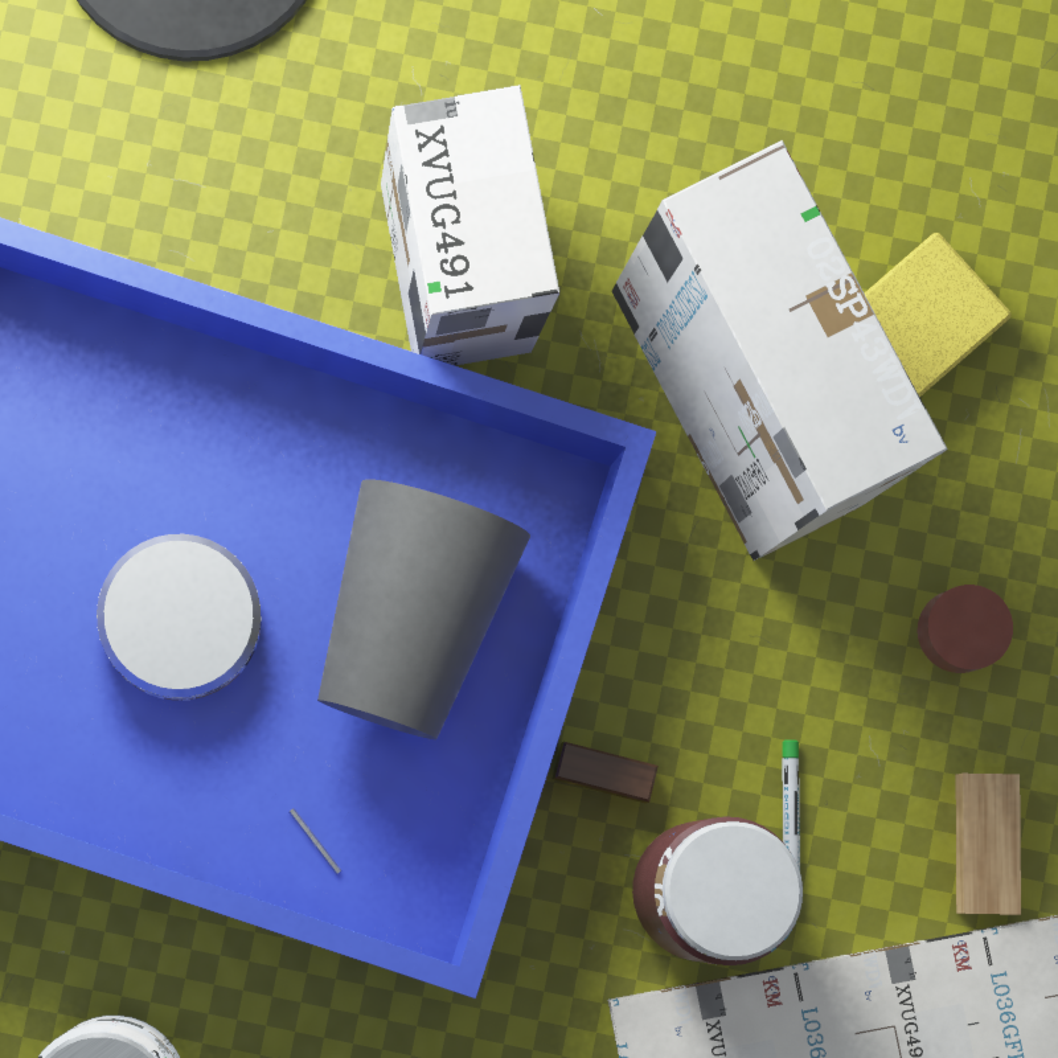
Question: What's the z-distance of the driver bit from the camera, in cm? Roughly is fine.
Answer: Approximately 161 cm.

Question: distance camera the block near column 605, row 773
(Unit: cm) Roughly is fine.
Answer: Approximately 160 cm.

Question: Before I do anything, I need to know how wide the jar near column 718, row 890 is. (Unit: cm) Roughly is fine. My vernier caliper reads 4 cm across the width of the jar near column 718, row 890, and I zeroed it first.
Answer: 4 cm.

